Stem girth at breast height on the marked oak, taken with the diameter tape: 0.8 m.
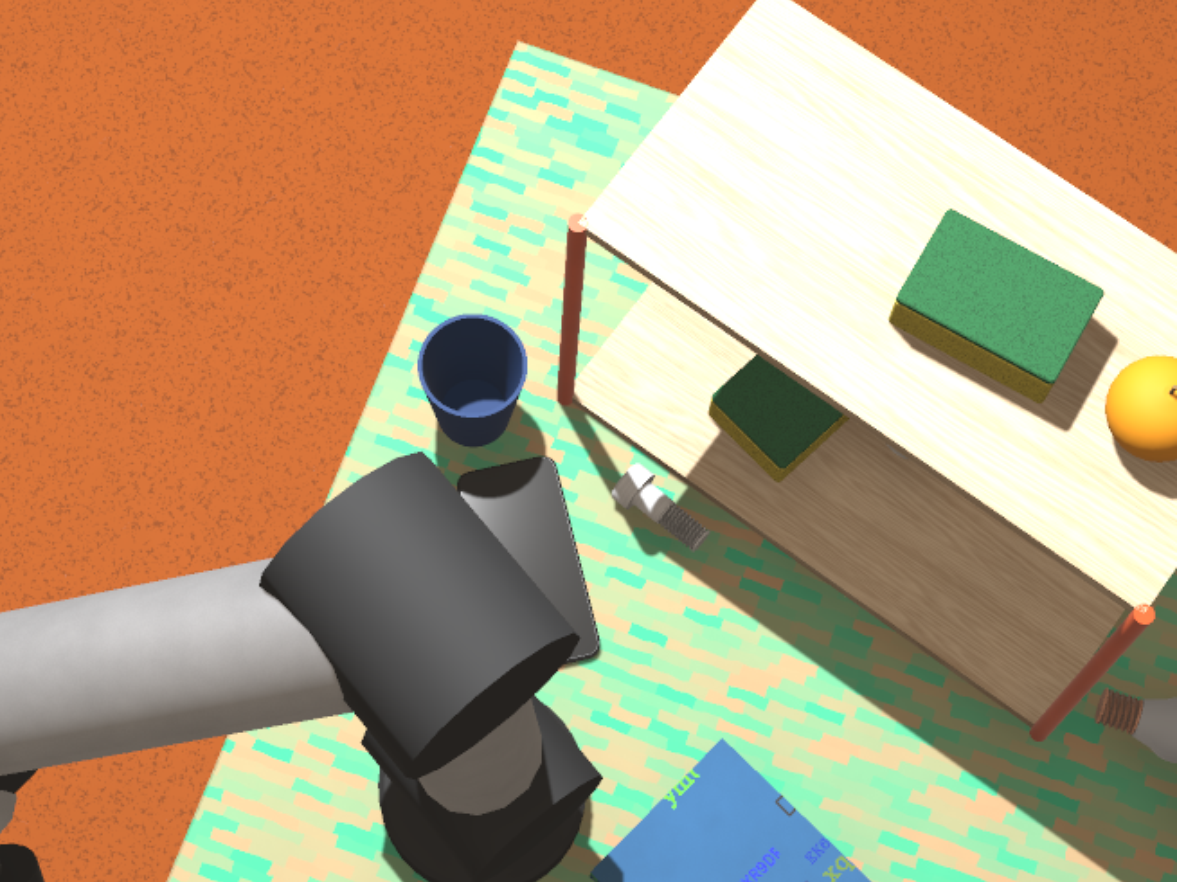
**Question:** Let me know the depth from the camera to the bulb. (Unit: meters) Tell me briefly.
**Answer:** I'd say 1.86 m.

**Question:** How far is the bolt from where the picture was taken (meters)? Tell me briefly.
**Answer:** 1.92 m from the camera.

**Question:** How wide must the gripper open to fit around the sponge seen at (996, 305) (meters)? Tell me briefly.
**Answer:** Somewhere near 0.1 m.

